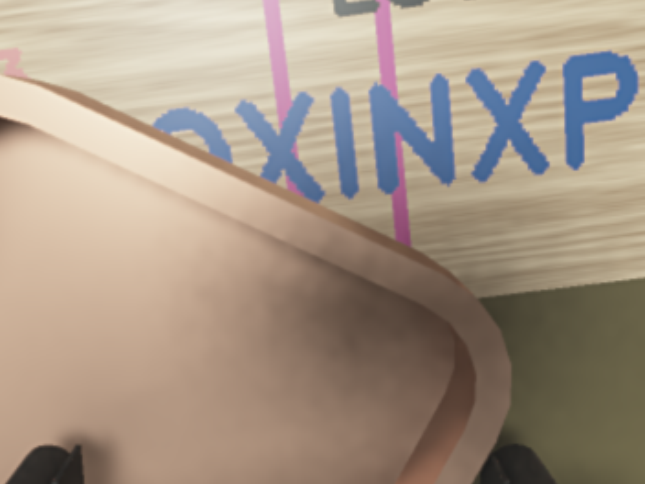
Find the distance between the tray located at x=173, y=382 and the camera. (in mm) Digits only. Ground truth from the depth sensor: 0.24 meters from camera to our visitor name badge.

146

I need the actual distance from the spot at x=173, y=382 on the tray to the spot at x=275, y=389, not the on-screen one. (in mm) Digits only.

22

